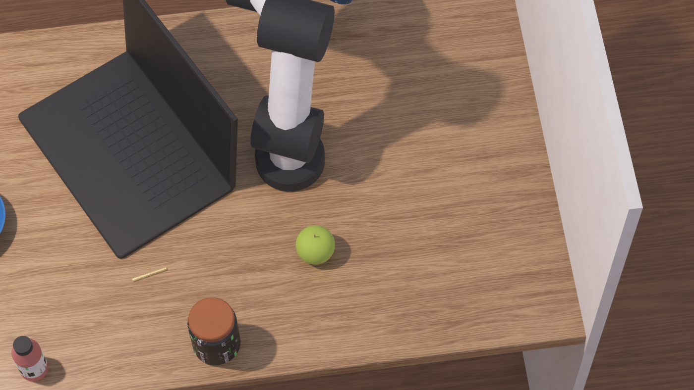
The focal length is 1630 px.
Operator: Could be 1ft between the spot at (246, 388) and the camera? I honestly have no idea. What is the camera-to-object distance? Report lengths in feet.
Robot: 11
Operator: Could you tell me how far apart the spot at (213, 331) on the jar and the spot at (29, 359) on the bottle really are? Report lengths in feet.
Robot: 1
